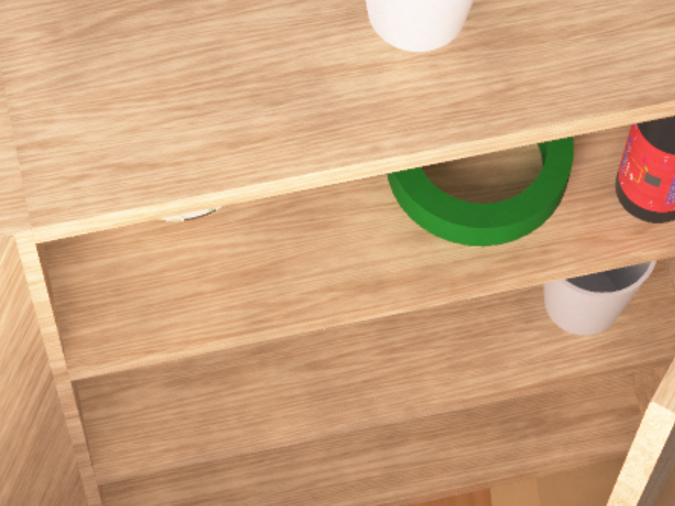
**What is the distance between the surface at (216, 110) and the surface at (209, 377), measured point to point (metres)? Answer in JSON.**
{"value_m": 0.361}

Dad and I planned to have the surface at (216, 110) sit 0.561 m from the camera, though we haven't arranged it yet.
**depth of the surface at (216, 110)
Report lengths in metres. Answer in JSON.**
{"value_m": 1.048}

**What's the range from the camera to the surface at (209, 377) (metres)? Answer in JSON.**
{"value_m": 1.374}

